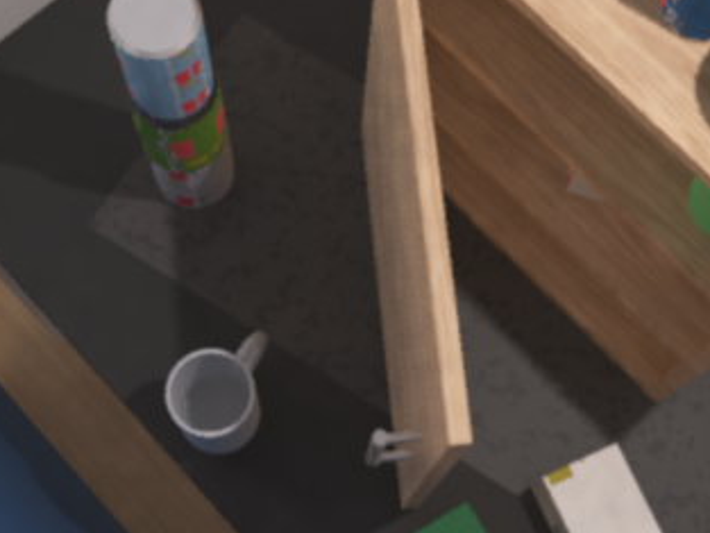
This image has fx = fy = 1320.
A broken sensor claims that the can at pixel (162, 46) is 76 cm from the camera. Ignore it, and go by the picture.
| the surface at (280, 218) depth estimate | 126 cm |
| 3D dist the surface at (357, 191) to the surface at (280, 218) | 8 cm |
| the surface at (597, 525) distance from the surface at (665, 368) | 18 cm |
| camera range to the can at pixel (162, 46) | 93 cm |
